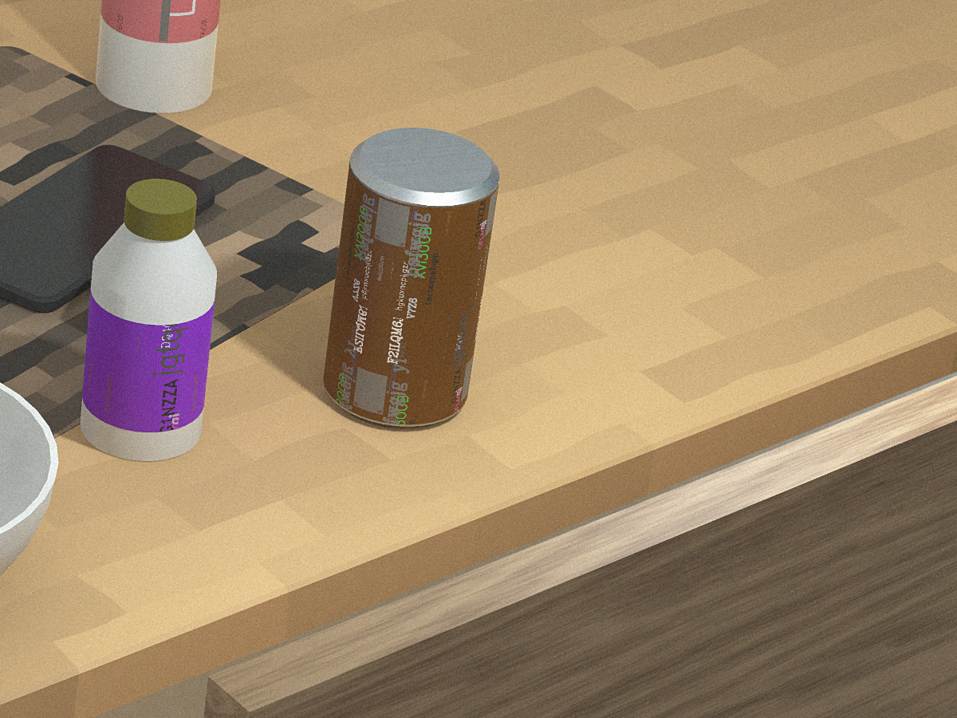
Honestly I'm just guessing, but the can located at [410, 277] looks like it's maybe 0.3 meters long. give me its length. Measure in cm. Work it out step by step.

Depth ≈ 157.8 cm
Edge pixels: (387, 427), (430, 129)
Span in the image = √((430 − 387)² + (427 − 129)²) = 301 px
Focal length ≈ 3550 px
Actual span = depth × span in the image / focal length = 157.8 × 301 / 3550 = 13.4 cm
